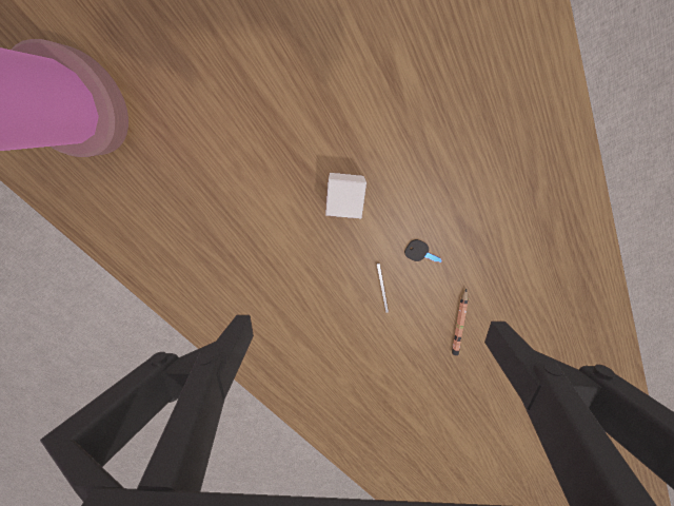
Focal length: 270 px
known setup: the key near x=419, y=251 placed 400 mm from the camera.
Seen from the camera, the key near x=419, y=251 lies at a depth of 400 mm.
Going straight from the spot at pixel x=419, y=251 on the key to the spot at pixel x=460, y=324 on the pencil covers 159 mm.
